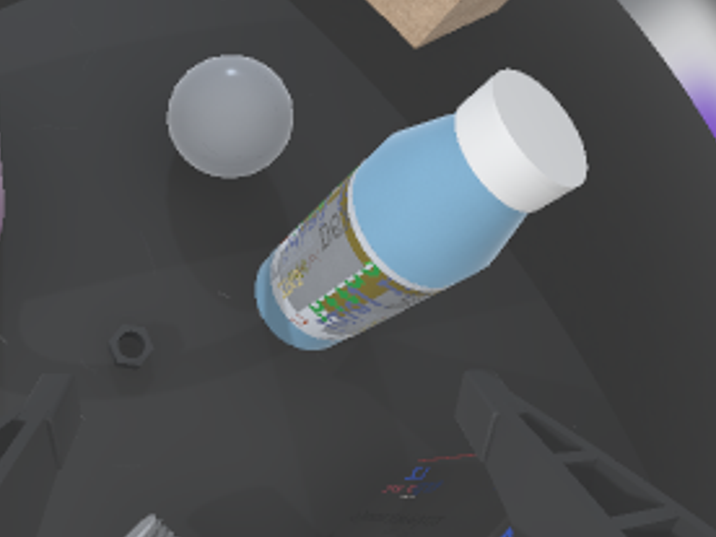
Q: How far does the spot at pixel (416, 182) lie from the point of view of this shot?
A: The spot at pixel (416, 182) sits about 12.6 centimeters away.
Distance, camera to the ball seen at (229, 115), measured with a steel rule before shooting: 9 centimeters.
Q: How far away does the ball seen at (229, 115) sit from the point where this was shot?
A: 9 centimeters.
